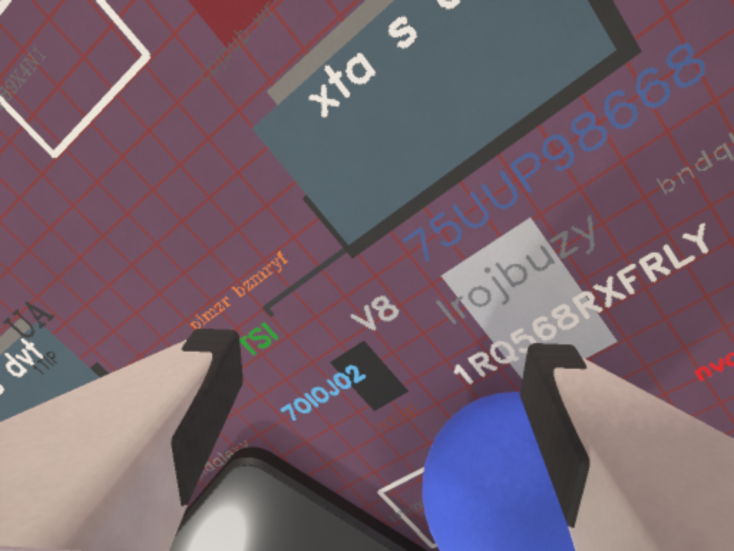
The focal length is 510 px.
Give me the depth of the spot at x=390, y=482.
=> The camera is separated from the spot at x=390, y=482 by 0.177 m.
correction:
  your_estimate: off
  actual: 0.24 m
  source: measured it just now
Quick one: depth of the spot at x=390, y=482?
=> The range from the camera to the spot at x=390, y=482 is 0.24 m.
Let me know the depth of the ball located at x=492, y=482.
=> Relative to the camera, the ball located at x=492, y=482 sits at a depth of 0.16 m.
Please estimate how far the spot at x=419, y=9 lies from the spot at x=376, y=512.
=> Measured in 3D, the distance from the spot at x=419, y=9 to the spot at x=376, y=512 is 0.217 m.
